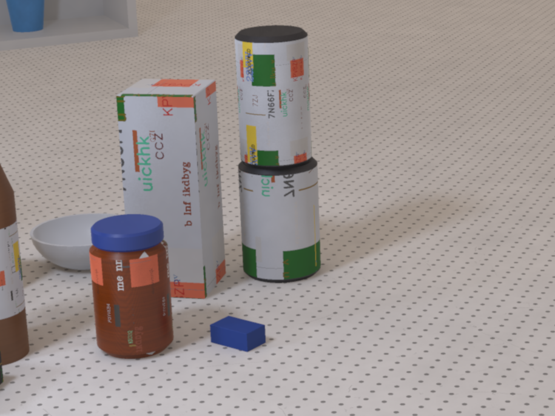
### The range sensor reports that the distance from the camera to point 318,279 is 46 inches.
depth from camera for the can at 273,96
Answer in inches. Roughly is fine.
~44 inches

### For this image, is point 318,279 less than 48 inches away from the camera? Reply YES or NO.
YES

